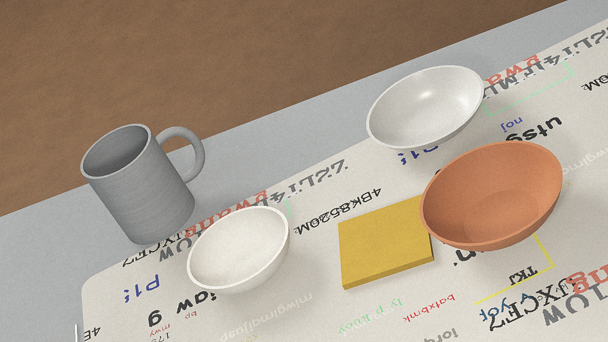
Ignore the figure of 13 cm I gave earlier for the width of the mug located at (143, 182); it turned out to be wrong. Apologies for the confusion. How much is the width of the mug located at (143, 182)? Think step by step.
Distance from the camera: about 114.1 cm
Endpoints: (106, 207), (200, 140)
Size in pixels = sqrt((200 - 106)^2 + (207 - 140)^2) = 115 px
Focal length: about 1150 px
Real size = distance from the camera * size in pixels / focal length = 114.1 * 115 / 1150 = 11.4 cm
